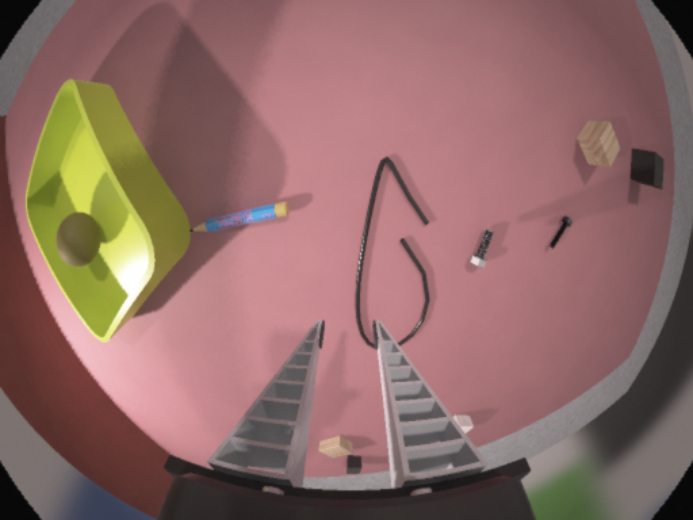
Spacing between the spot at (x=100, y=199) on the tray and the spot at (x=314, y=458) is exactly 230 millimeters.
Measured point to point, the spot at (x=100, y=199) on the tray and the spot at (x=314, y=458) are 230 millimeters apart.
